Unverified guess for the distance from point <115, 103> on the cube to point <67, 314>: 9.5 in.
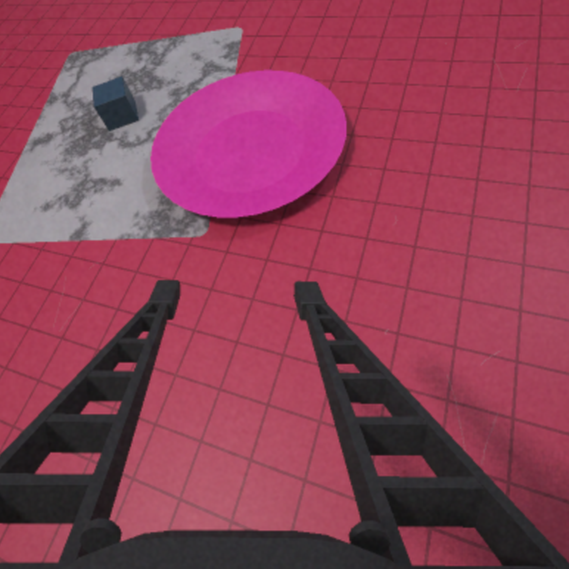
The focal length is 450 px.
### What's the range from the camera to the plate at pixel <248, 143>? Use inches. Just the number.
18.4

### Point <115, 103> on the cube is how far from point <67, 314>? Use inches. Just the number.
9.8

